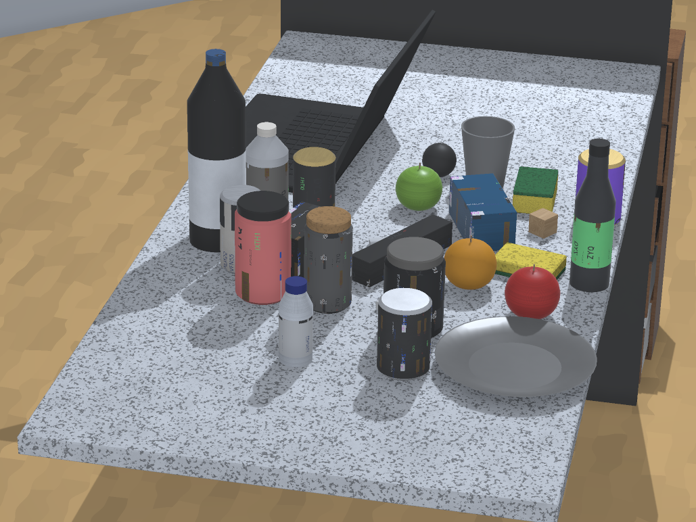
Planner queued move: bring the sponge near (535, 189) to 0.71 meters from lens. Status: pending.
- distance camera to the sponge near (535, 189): 3.49 meters.
